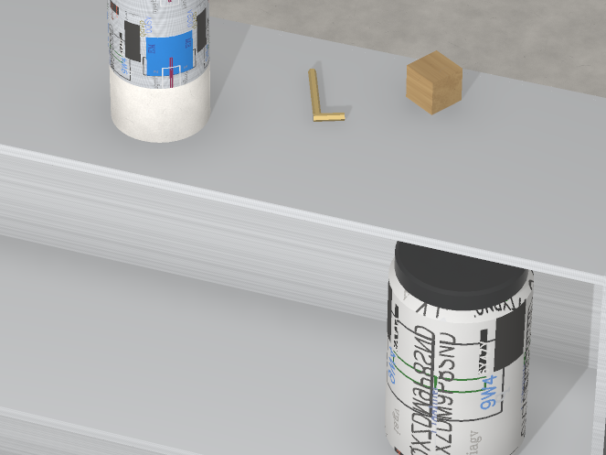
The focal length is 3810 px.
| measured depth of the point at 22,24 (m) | 2.36 |
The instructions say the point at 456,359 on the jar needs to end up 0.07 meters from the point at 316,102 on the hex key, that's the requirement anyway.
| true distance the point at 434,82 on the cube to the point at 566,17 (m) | 2.74 |
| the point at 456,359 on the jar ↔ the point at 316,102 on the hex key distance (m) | 0.18 |
